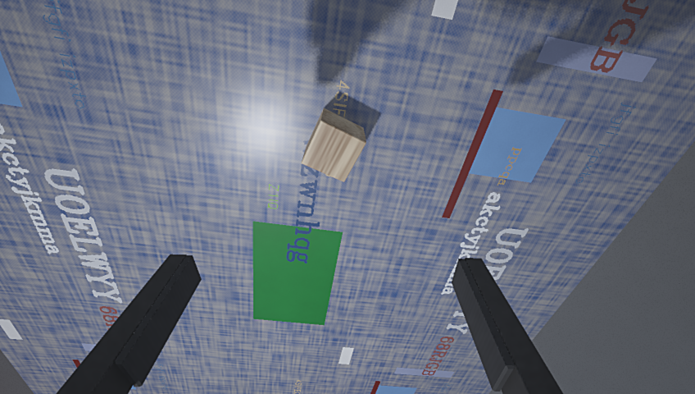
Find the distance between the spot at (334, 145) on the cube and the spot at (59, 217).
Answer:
approximately 0.24 m
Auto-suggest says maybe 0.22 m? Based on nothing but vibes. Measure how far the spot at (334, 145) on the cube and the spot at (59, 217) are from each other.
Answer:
approximately 0.24 m
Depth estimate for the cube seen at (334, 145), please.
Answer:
approximately 0.175 m
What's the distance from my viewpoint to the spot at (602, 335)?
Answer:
approximately 1.66 m
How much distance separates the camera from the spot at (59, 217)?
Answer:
approximately 0.235 m
